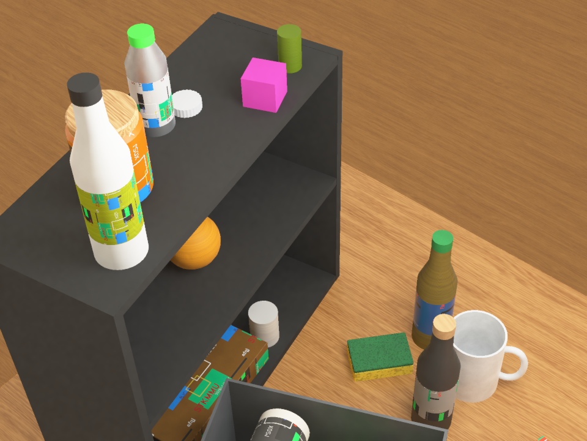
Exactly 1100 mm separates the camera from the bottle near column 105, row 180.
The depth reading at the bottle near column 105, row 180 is 1100 mm.
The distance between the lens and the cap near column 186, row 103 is 1409 mm.
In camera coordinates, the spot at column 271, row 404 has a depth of 1512 mm.
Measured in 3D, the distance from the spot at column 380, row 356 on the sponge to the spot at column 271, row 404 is 284 mm.
